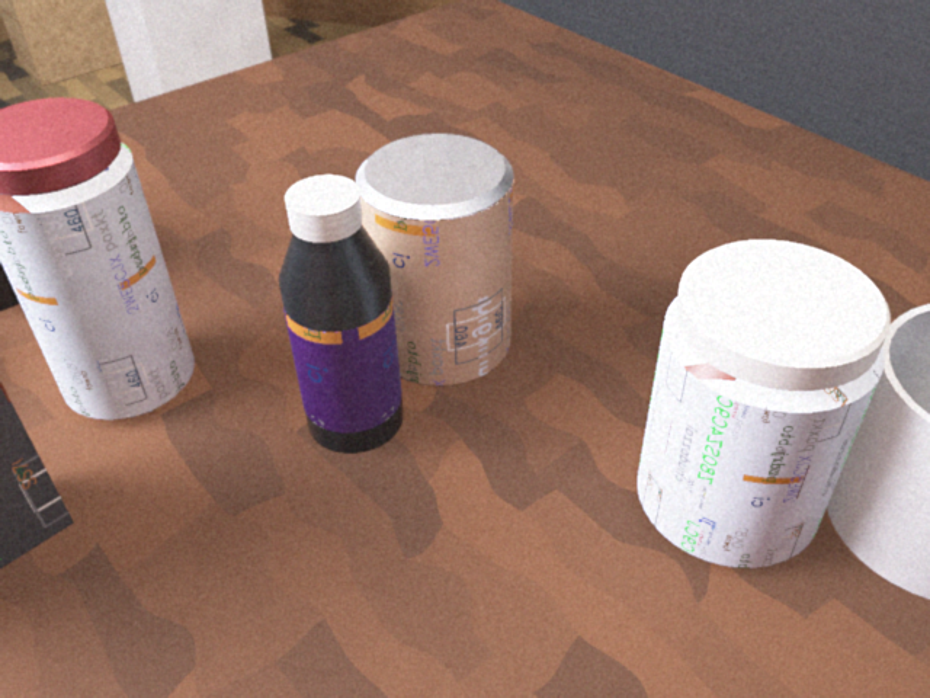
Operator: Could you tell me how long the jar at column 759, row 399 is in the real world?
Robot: It's 133 mm long.
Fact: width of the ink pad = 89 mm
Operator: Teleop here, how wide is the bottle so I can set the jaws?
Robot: Something like 46 mm.
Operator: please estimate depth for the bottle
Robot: Depth: 363 mm.
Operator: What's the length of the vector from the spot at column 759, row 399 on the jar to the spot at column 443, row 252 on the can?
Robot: Around 156 mm.
